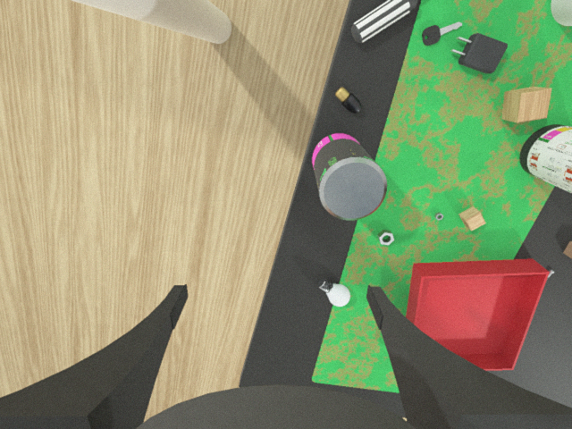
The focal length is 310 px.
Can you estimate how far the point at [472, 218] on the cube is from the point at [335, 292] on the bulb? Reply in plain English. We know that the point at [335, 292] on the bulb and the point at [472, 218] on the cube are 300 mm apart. No need to estimate: it's 300 mm.
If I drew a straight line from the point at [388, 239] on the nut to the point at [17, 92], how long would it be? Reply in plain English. 1803 mm
